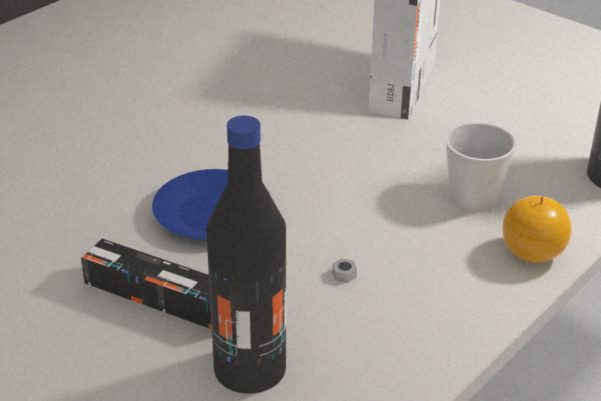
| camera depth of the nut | 126 centimeters |
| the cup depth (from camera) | 131 centimeters |
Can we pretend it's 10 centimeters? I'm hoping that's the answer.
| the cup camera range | 131 centimeters |
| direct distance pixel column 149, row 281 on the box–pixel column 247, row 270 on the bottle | 21 centimeters |
